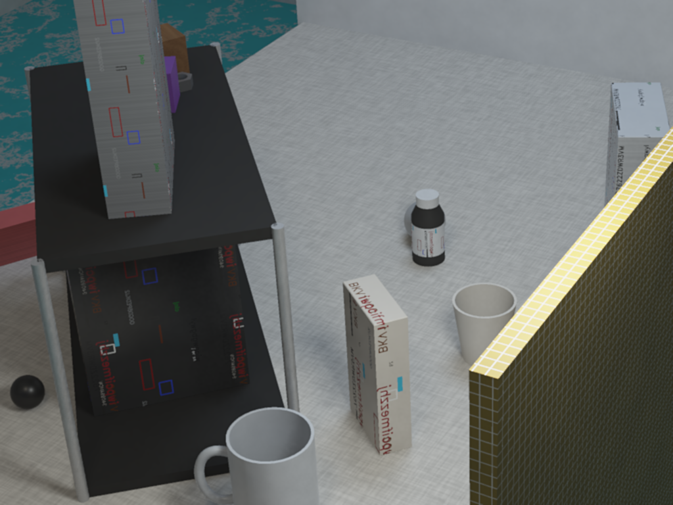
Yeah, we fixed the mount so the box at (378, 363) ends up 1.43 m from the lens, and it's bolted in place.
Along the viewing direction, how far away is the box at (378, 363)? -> 1.43 m
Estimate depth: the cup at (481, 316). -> approx. 1.65 m
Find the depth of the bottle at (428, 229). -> approx. 1.79 m
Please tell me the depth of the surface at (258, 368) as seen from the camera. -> approx. 1.62 m
